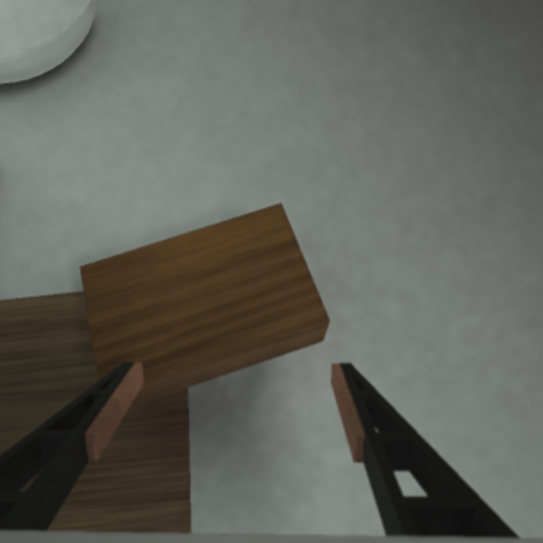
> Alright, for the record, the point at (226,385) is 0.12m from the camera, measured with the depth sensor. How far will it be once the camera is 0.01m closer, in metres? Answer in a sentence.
It works out to 0.11m.
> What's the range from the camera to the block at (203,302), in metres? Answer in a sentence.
It's 0.105m away.
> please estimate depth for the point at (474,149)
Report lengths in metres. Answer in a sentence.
The depth is 0.15m.
